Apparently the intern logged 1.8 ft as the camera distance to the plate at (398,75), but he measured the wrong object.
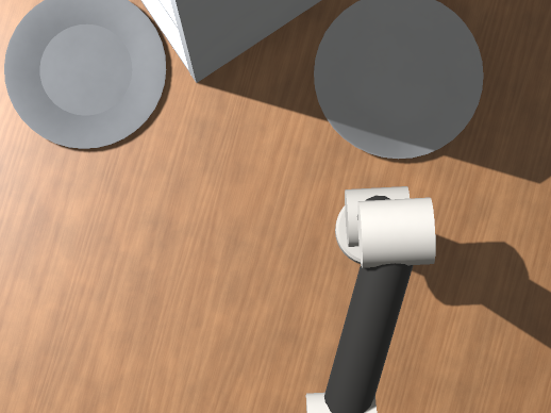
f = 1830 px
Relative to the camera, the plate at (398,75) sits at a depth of 8.3 ft.
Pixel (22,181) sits 8.3 ft from the camera.
